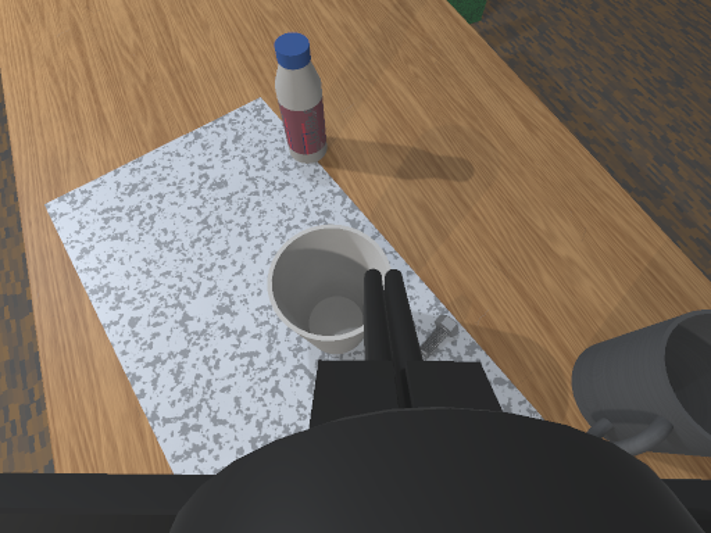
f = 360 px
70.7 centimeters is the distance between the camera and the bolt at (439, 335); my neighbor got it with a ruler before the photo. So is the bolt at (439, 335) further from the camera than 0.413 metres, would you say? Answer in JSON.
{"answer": true}
